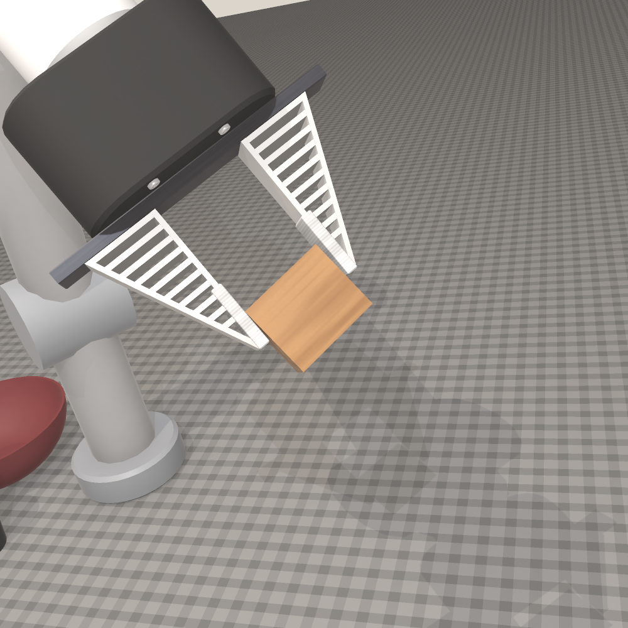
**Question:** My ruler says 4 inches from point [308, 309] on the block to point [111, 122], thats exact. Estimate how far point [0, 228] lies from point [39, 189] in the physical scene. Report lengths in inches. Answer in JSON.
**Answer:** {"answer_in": 2}

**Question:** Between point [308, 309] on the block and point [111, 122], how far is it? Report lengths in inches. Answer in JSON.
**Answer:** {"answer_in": 4}

